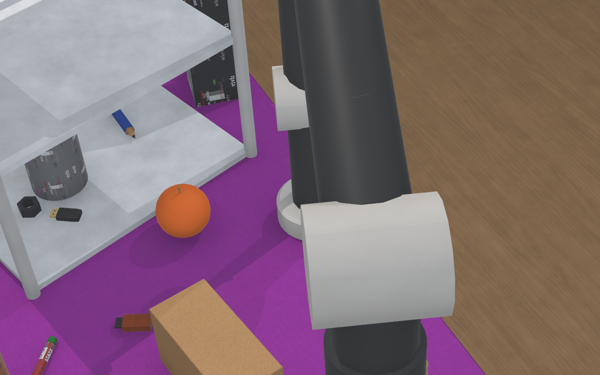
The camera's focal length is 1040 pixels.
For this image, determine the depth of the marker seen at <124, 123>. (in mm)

1438

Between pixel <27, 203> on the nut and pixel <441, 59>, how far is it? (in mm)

1740

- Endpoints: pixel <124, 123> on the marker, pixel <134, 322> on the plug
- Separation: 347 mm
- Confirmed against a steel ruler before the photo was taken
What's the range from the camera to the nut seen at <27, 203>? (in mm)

1345

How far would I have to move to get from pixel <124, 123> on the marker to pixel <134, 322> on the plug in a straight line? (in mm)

347

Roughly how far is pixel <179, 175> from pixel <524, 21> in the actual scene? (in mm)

1854

